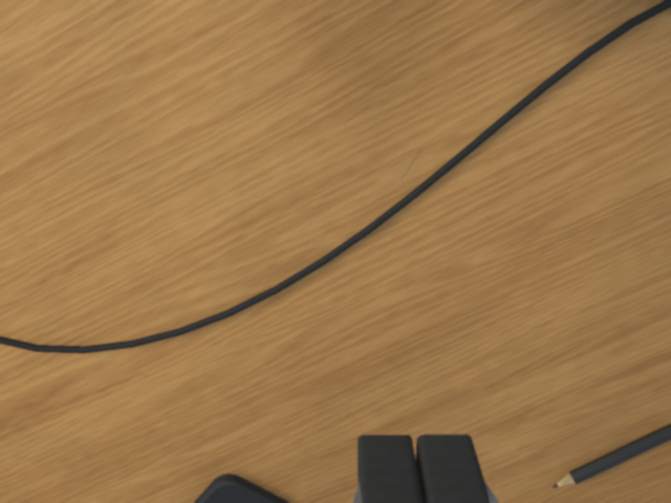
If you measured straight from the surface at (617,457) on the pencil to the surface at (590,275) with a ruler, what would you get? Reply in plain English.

As the crow flies, the surface at (617,457) on the pencil to the surface at (590,275) is 11 centimetres.

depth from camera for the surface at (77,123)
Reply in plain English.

The z-distance from the camera to the surface at (77,123) is 23.3 centimetres.

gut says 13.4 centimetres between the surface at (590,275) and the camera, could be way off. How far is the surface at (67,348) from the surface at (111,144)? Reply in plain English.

From the surface at (67,348) to the surface at (111,144) it is 10.1 centimetres.

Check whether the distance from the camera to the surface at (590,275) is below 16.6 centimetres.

no

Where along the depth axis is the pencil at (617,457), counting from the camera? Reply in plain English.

In camera coordinates, the pencil at (617,457) has a depth of 31 centimetres.

